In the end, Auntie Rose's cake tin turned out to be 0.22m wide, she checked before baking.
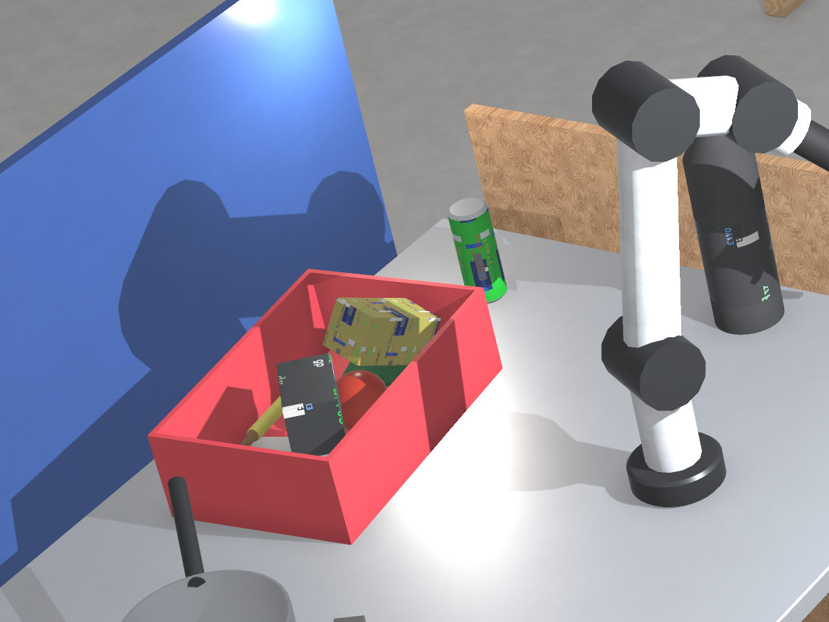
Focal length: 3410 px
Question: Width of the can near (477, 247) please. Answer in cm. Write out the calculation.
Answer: Depth ~ 437.3 cm
Edges: (457, 255), (497, 246)
Apparent size = sqrt((497 - 457)**2 + (255 - 246)**2) = 41 px
Real size = depth * apparent size / focal length = 437.3 * 41 / 3410 = 5.3 cm
